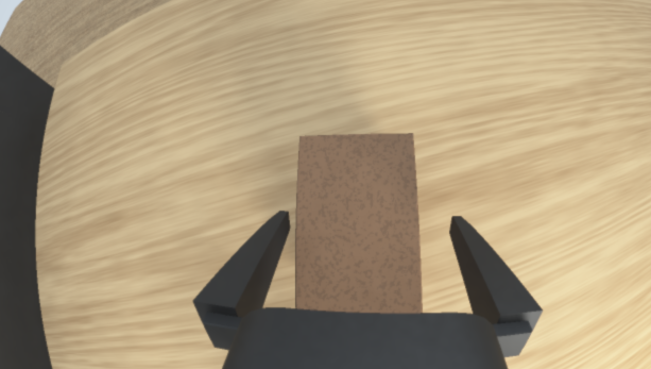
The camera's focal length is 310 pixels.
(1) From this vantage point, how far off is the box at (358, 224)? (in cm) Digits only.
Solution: 16.2
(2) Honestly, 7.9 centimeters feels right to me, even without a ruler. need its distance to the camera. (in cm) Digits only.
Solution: 16.2
